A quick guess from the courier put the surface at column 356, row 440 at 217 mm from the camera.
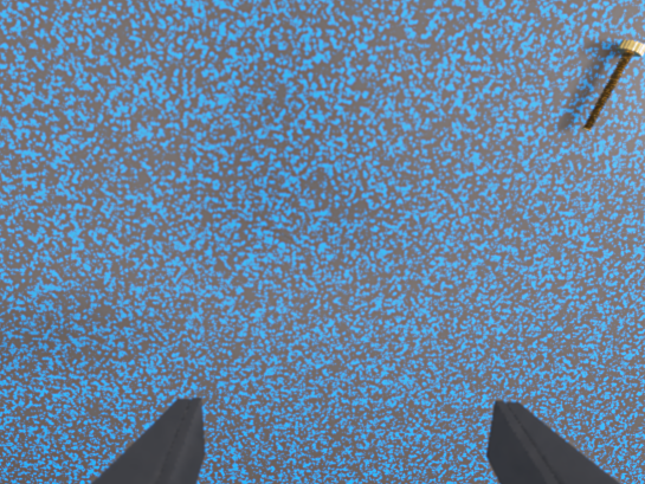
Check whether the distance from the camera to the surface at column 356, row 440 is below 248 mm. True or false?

True

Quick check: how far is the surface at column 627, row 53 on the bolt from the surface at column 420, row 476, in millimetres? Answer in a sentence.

Between the surface at column 627, row 53 on the bolt and the surface at column 420, row 476, the distance is 179 mm.

